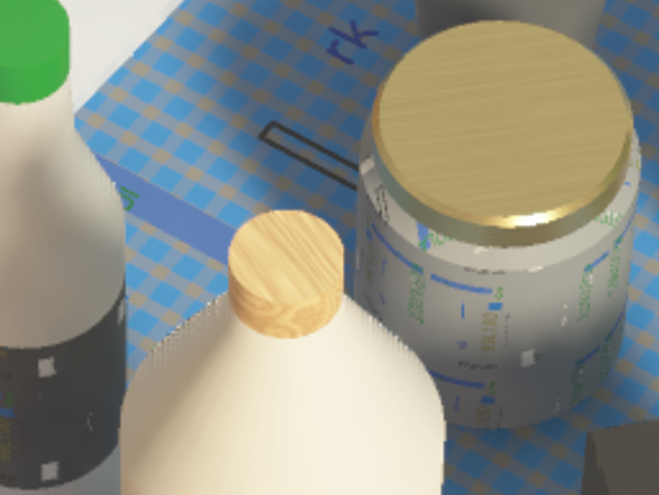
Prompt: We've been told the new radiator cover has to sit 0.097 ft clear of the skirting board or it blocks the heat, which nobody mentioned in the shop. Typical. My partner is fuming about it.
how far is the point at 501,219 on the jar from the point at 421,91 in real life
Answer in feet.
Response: around 0.2 ft

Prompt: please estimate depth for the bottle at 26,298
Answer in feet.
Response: around 5.7 ft

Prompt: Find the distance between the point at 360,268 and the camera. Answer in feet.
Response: around 6.1 ft

